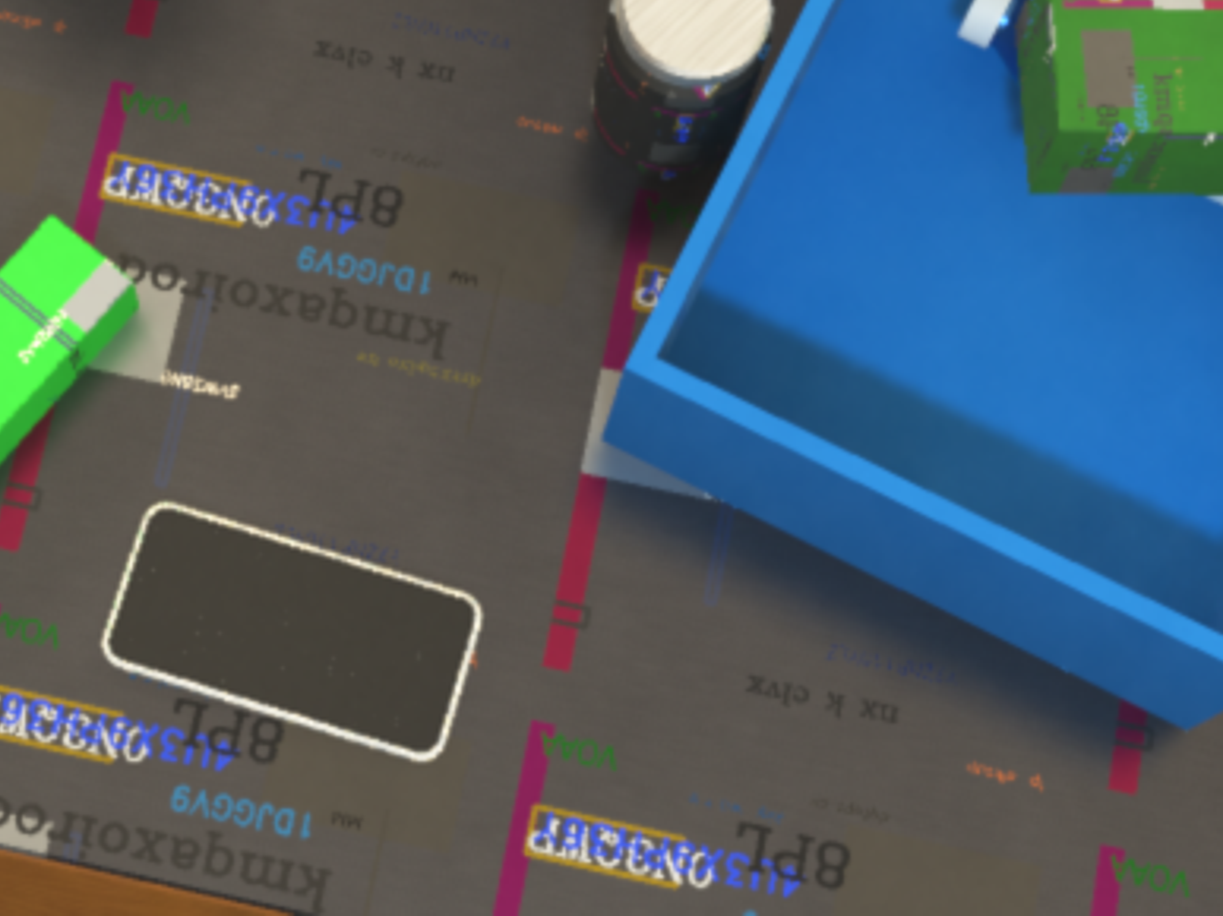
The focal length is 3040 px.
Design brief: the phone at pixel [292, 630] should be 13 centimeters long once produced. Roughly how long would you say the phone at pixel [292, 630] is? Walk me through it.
Depth ≈ 121.9 cm
Edge pixels: (123, 577), (461, 683)
Size in the image = √((461 − 123)² + (683 − 577)²) = 354 px
Physical size = depth × size in the image / focal length = 121.9 × 354 / 3040 = 14.2 cm
